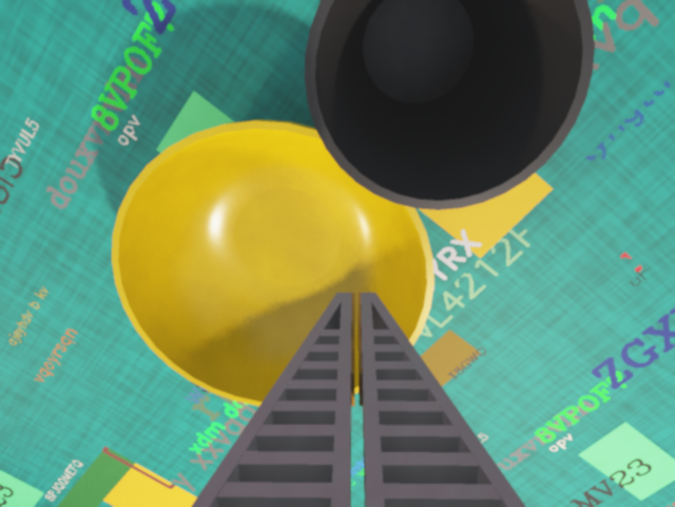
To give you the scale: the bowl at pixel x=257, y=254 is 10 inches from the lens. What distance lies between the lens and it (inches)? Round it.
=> 10 inches
